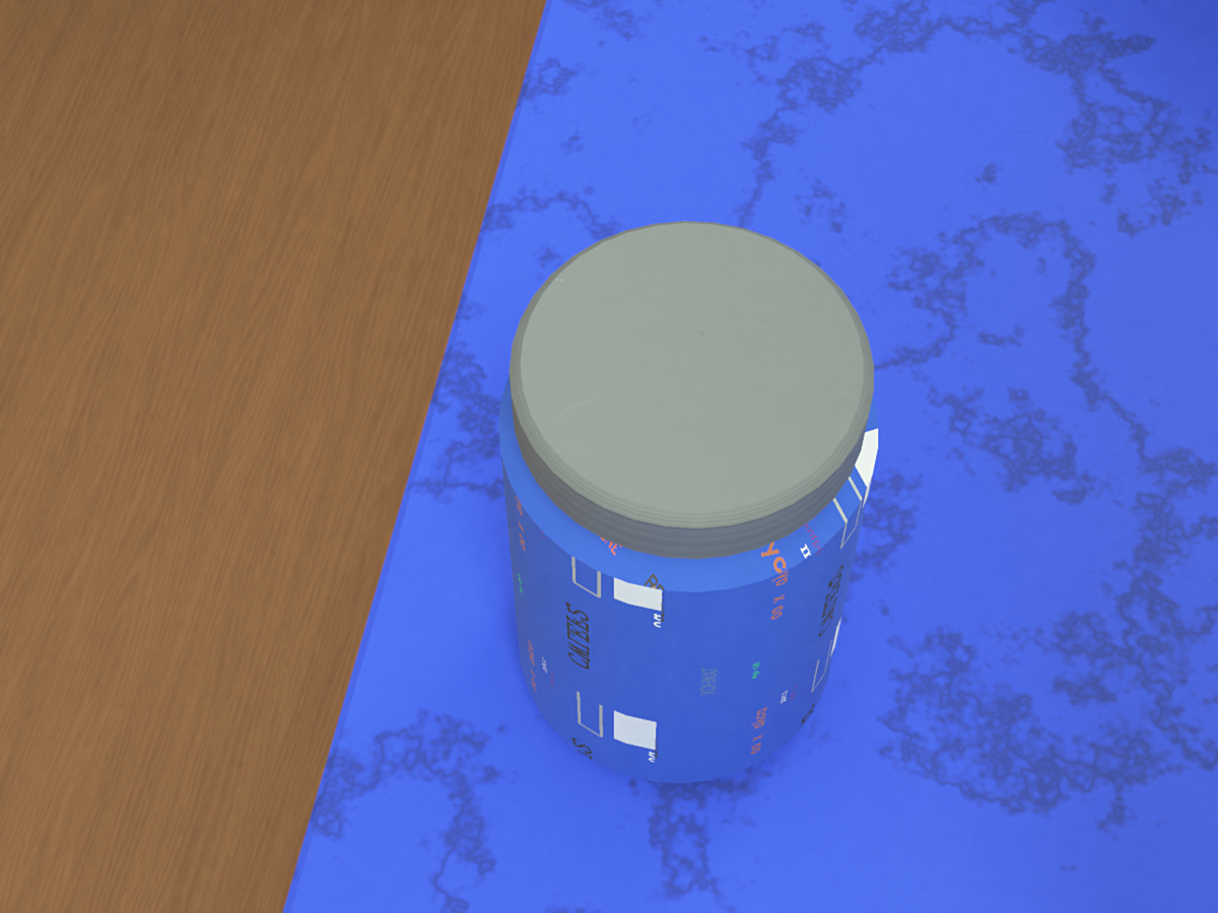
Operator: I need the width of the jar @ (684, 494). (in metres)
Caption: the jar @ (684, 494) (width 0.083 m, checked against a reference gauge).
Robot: 0.083 m
